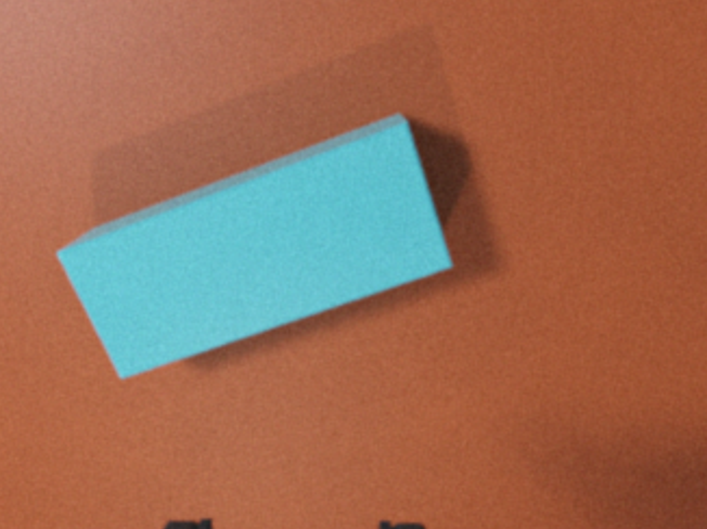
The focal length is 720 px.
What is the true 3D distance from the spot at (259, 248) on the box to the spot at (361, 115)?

Around 6 centimeters

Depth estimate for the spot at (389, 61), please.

Around 24.3 centimeters

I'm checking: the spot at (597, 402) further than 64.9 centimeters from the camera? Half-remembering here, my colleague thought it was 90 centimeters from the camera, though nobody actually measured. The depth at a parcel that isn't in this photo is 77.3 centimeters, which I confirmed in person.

No

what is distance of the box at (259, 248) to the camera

Around 22.2 centimeters

